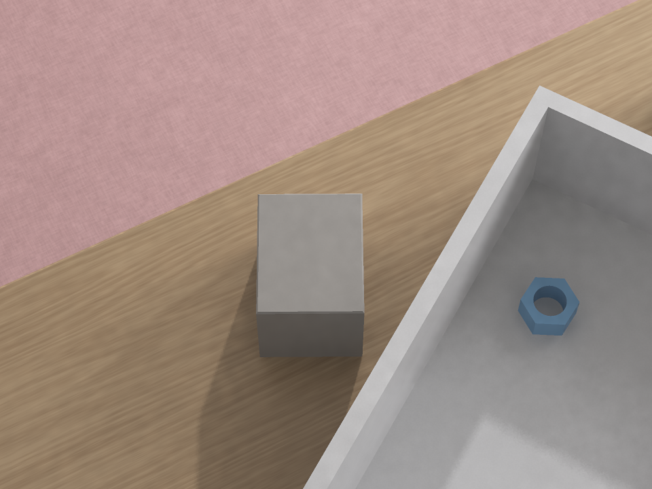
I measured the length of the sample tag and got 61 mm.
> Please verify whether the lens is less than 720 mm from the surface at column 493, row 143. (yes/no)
no
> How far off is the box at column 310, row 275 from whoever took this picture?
813 mm
